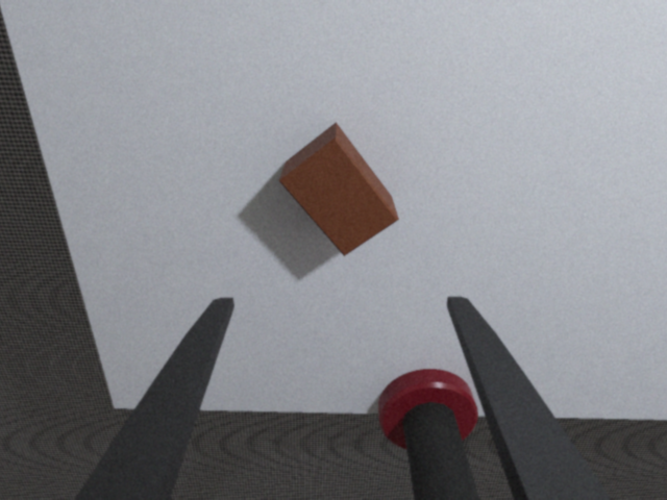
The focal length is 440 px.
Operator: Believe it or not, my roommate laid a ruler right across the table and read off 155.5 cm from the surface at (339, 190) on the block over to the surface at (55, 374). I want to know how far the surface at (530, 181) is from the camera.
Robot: 31.2 cm.
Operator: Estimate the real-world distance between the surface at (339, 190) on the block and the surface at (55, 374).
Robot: That's given as 155.5 cm.
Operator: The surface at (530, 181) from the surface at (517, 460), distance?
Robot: It comes to 26.7 cm.
